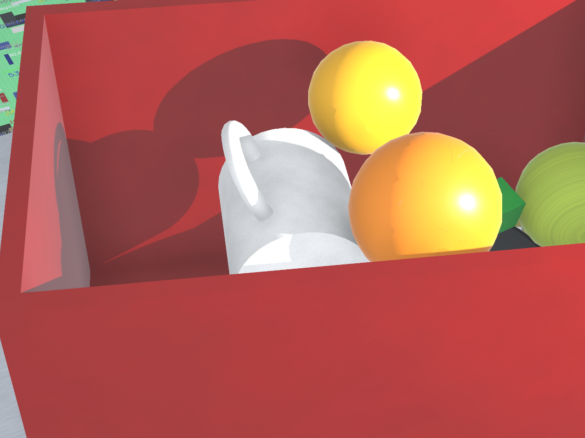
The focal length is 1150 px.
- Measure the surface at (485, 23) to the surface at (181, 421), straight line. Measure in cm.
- 33.1 centimeters
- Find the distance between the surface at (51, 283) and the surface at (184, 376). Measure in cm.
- 11.4 centimeters
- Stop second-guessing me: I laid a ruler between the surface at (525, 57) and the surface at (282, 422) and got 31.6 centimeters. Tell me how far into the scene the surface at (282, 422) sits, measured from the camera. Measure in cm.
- 58.6 centimeters
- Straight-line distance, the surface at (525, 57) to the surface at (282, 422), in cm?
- 31.6 centimeters
